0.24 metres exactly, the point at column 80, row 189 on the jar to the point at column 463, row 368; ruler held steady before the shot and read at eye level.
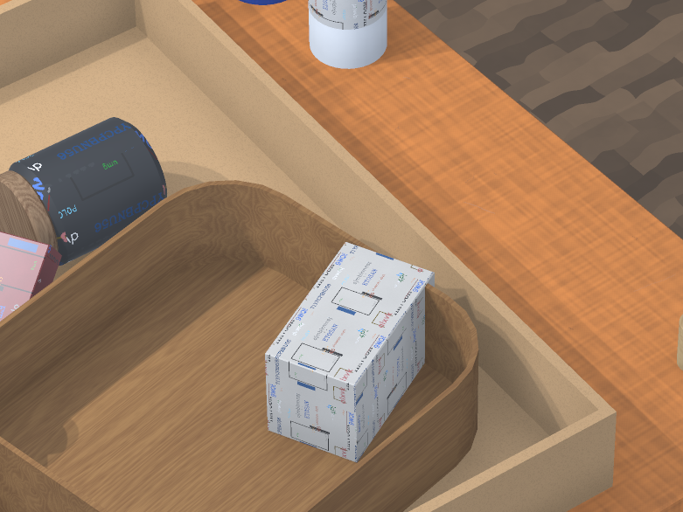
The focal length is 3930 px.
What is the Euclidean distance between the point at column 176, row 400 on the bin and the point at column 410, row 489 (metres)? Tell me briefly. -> 0.15 metres
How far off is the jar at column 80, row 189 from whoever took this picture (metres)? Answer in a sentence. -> It's 2.18 metres away.
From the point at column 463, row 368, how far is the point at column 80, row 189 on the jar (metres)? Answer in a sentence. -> It's 0.24 metres, as stated.
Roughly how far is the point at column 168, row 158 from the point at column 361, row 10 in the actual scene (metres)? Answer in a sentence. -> I get 0.14 metres.
